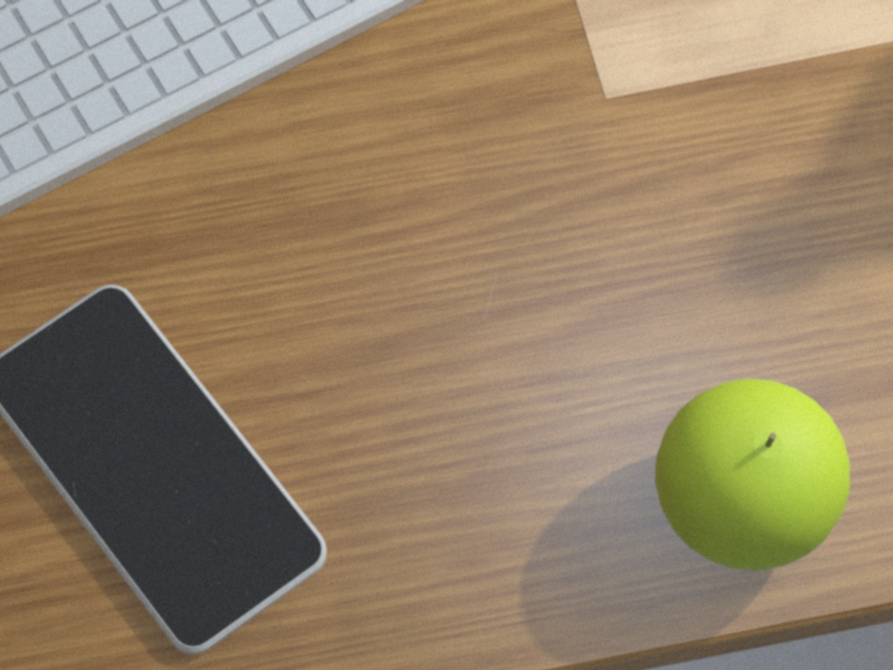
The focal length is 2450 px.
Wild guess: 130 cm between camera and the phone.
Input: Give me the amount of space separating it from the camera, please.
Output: 103 cm
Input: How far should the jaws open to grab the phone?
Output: 7.7 cm
